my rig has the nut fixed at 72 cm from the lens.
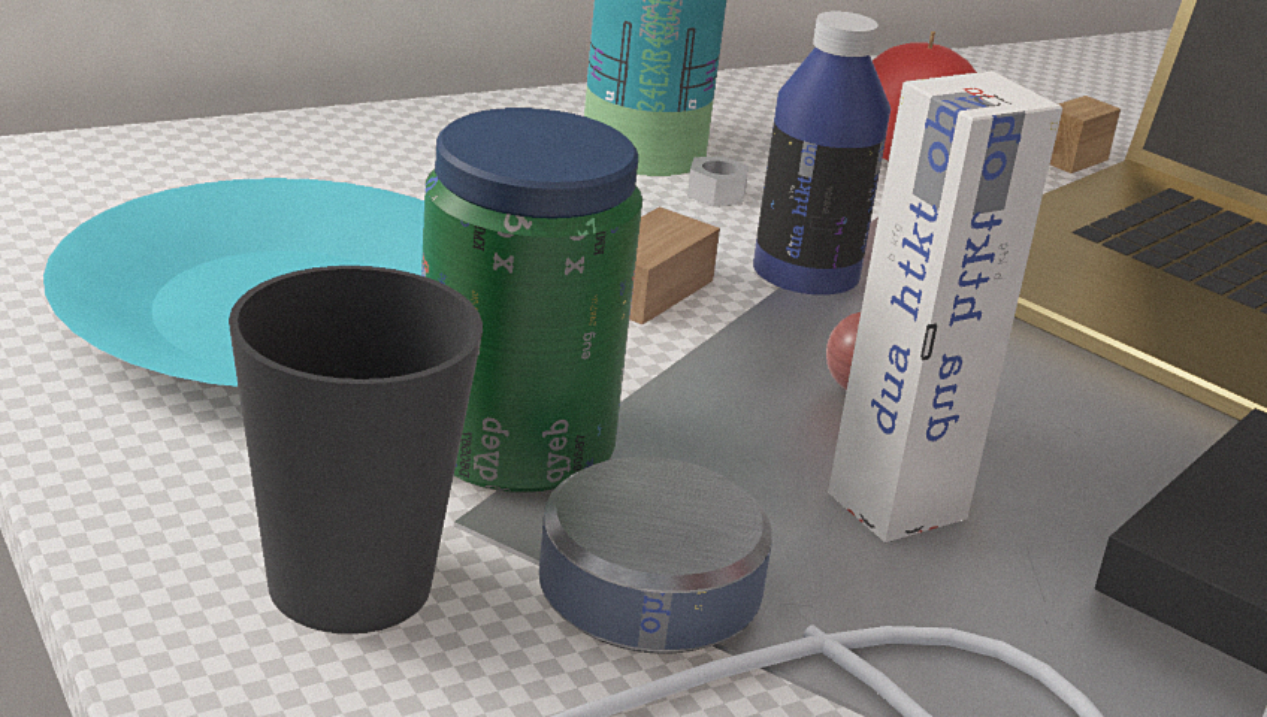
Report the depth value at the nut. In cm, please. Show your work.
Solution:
Depth ≈ 72.0 cm (given)
There's nothing to calculate: the depth is 72.0 cm.
